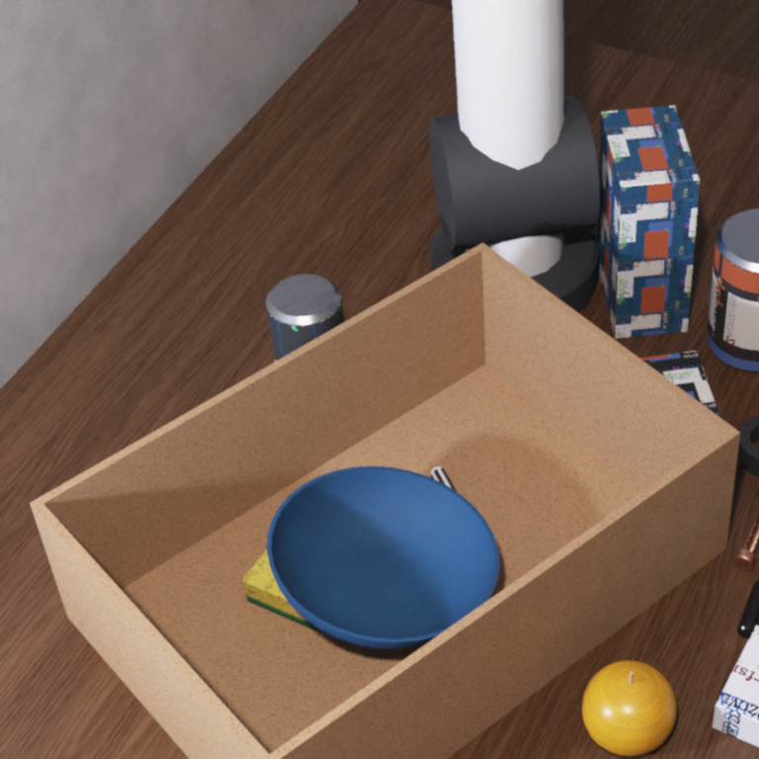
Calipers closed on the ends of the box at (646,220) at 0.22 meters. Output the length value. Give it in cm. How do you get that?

Actual size: about 22.0 cm (given)
No estimate is needed, so the answer is 22.0 cm.
